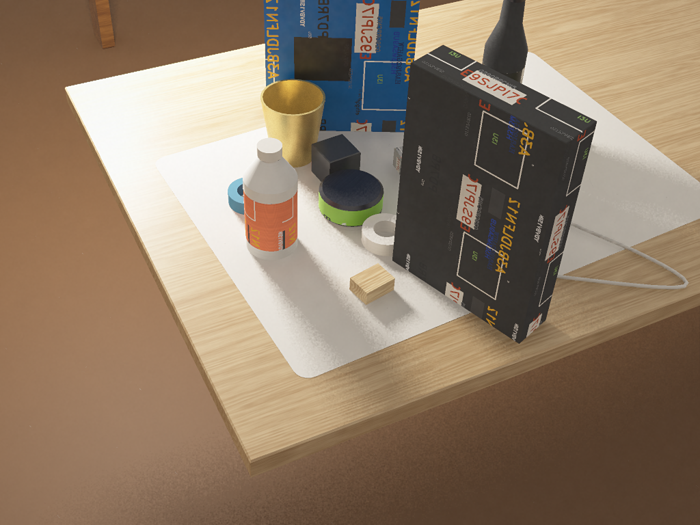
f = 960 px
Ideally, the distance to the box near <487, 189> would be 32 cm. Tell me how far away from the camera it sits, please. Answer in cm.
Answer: 102.7 cm.
